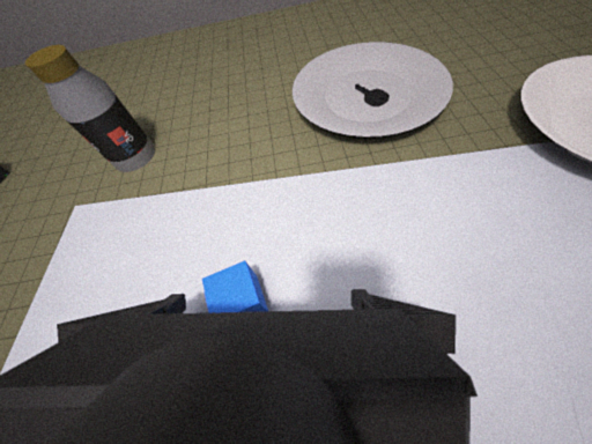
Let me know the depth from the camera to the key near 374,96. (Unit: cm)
~27.9 cm.
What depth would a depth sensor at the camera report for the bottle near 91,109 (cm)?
~22 cm.
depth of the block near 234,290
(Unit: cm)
~16.4 cm.
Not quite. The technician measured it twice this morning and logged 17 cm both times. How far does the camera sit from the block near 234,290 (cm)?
17 cm.
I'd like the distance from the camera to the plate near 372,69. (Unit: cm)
~31.9 cm.
